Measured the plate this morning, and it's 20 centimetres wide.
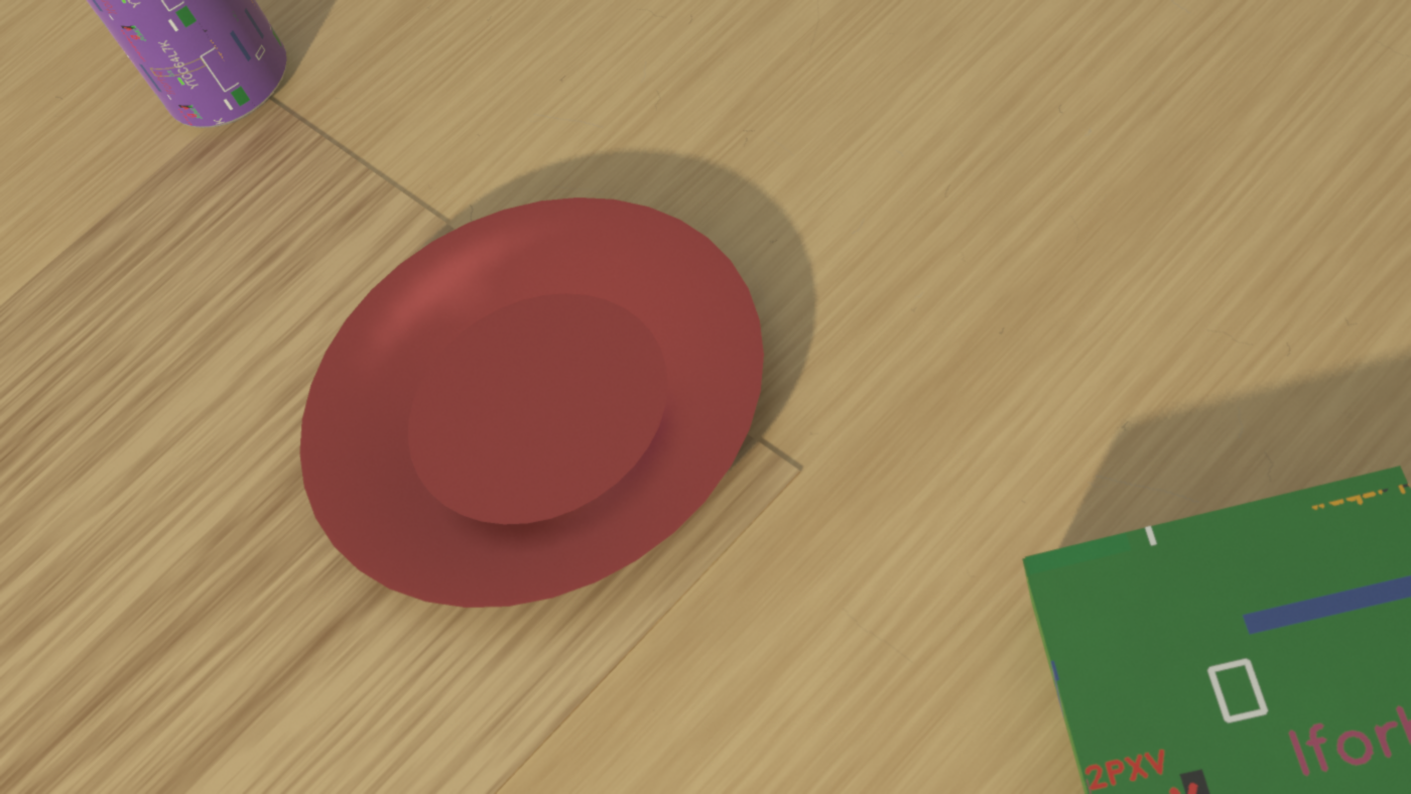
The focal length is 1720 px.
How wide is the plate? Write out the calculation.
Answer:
Real size = 20.0 cm, as given
There's nothing to calculate: the width is 20.0 cm.
